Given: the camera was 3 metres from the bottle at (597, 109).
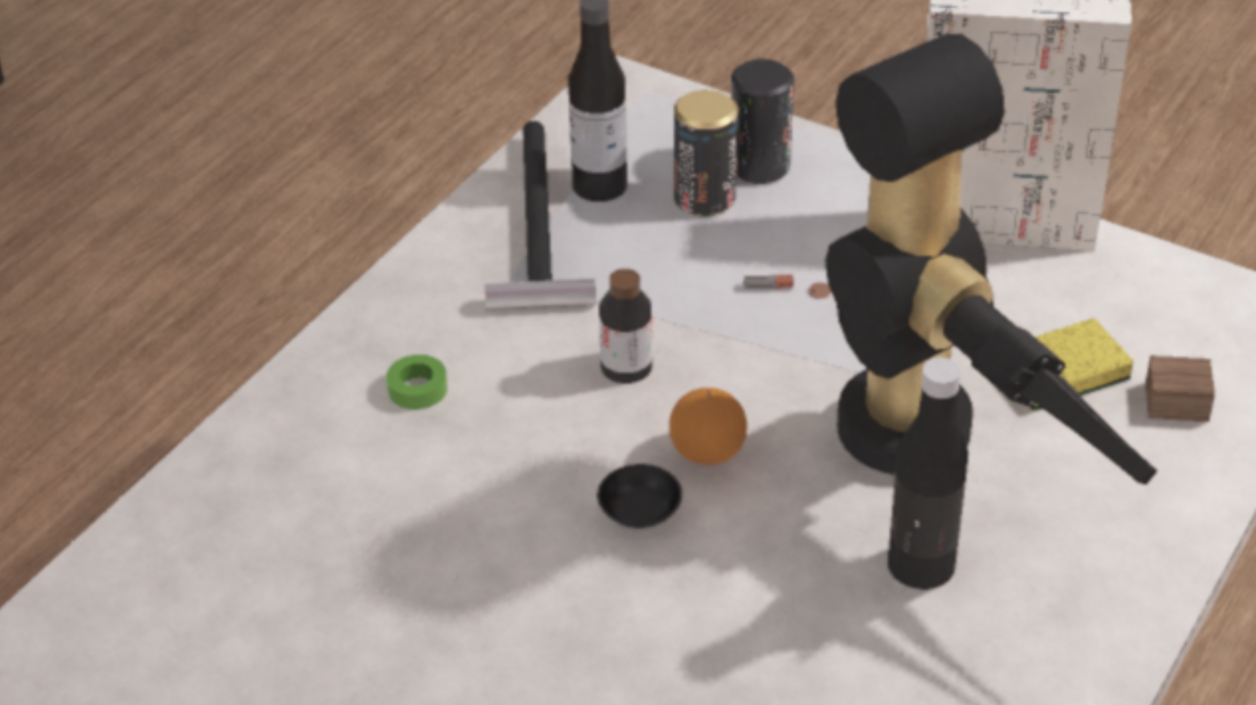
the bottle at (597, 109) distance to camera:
3 metres
